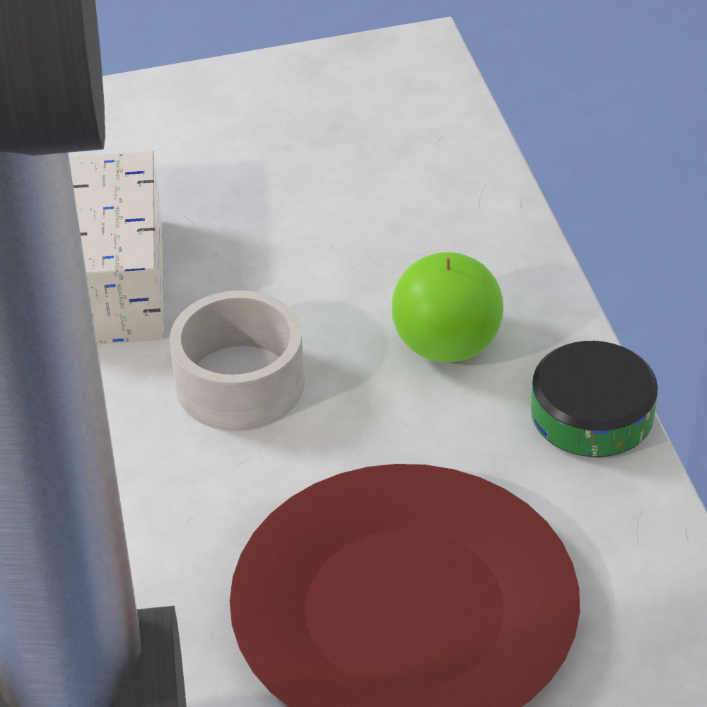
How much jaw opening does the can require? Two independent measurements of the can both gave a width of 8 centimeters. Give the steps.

Actual size = 8.0 cm (given)
So the width is 8.0 cm.
